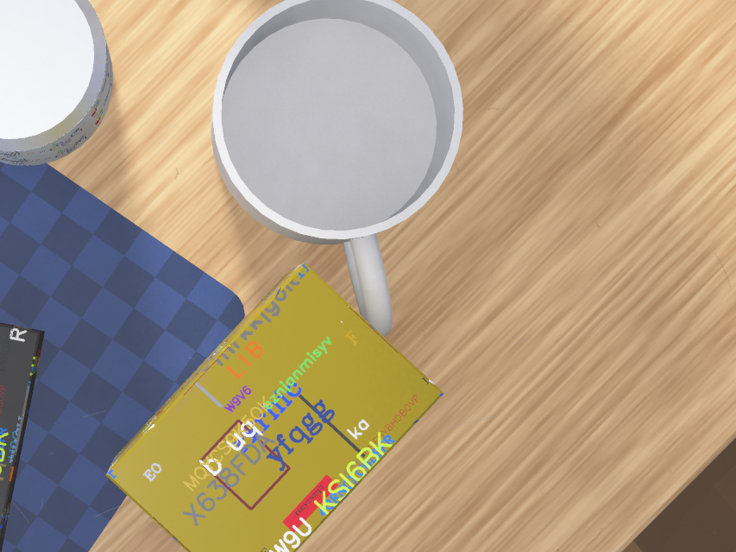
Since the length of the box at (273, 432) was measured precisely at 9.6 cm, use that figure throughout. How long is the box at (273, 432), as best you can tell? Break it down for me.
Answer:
Physical span ≈ 9.6 cm (from the question)
Answer: 9.6 cm
